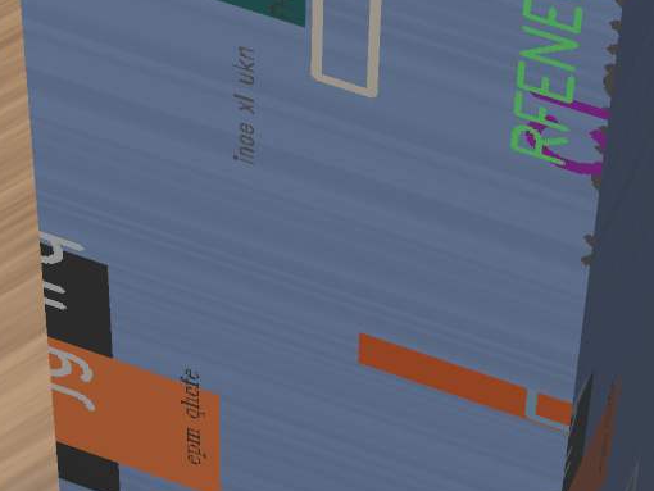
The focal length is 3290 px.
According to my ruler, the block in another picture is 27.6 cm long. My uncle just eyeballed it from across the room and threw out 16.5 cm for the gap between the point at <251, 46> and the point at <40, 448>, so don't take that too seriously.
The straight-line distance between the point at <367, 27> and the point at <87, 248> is 6.8 cm.
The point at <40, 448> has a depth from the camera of 56.5 cm.
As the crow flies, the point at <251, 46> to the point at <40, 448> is 19.9 cm.
